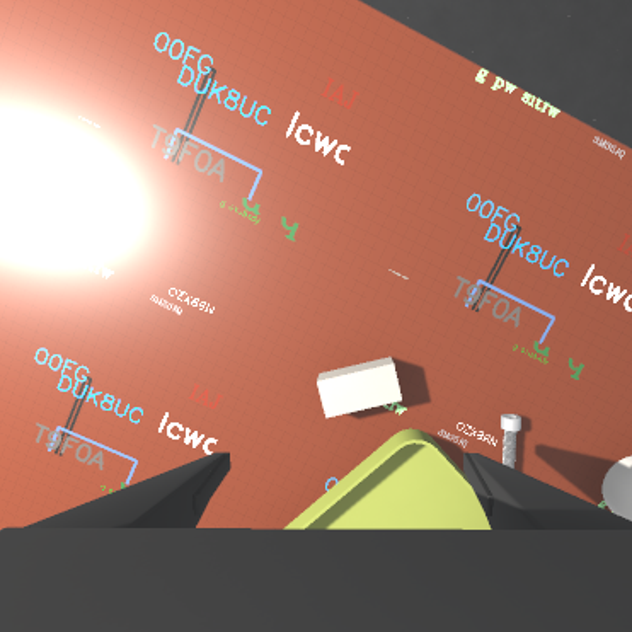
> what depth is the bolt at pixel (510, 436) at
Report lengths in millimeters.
305 mm
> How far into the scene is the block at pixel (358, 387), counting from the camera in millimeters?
299 mm
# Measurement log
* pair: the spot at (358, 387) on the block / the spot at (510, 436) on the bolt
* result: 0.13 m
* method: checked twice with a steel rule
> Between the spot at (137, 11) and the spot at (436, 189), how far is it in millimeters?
247 mm
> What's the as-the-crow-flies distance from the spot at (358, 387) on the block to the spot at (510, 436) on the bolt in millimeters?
130 mm
